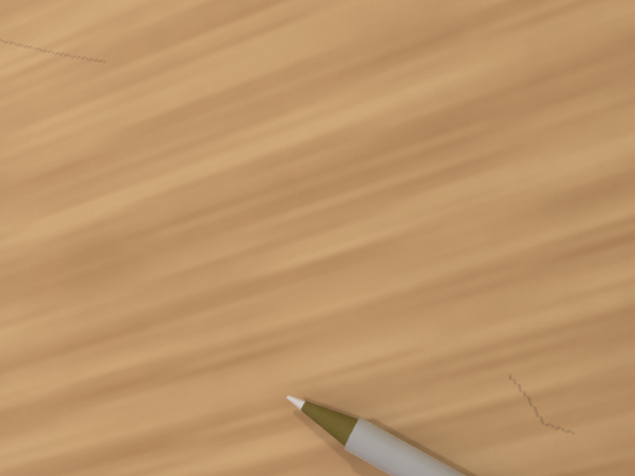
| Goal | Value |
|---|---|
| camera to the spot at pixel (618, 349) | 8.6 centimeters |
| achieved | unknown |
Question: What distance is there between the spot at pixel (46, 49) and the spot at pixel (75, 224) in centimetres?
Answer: 4.4 centimeters

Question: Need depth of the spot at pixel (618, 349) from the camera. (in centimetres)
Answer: 14.7 centimeters

